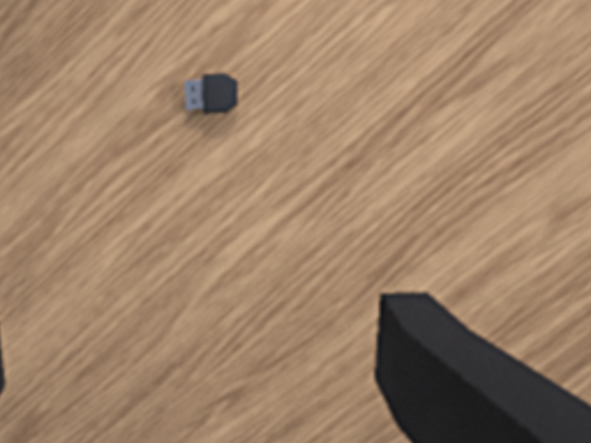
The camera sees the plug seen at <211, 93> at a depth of 0.336 meters.
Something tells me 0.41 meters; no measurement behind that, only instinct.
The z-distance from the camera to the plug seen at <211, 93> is 0.336 meters.
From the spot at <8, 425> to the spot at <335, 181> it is 0.239 meters.
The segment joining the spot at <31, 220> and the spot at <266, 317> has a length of 0.141 meters.
